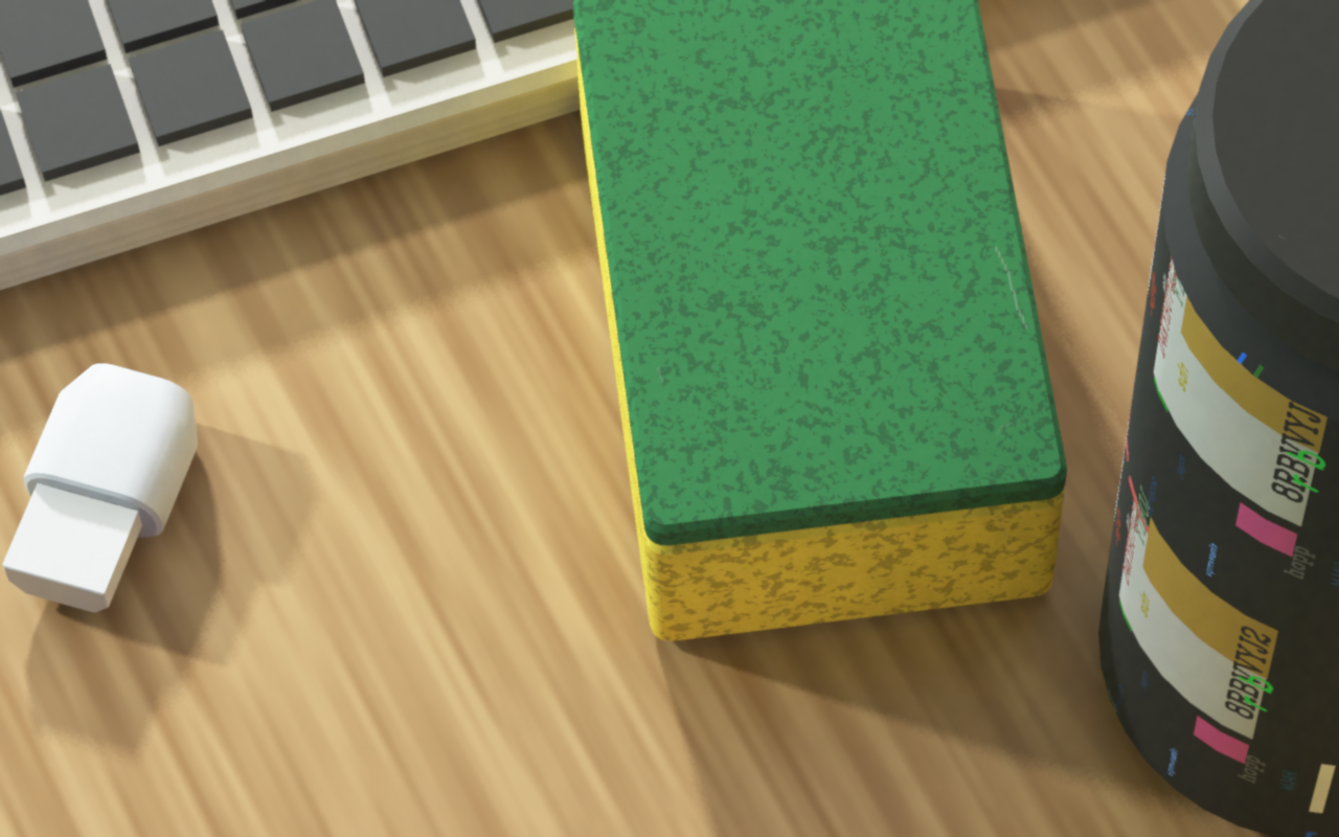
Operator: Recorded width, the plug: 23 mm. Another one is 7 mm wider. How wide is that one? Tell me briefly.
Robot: That comes to 30 mm.
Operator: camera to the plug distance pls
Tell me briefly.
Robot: The depth of the plug is 688 mm.
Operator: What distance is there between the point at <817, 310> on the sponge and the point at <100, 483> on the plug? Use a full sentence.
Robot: Taking depth into account, the point at <817, 310> on the sponge and the point at <100, 483> on the plug are 116 mm apart.
